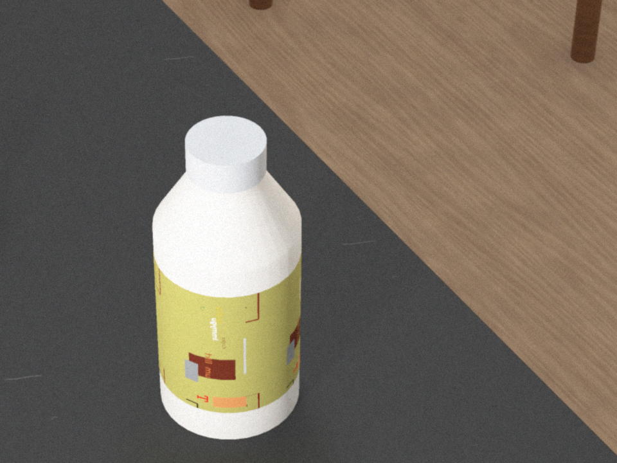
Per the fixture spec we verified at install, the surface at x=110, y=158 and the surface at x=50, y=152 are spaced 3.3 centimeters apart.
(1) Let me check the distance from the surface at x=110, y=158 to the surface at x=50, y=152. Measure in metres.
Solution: 0.033
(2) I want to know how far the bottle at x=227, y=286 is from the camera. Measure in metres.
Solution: 0.826
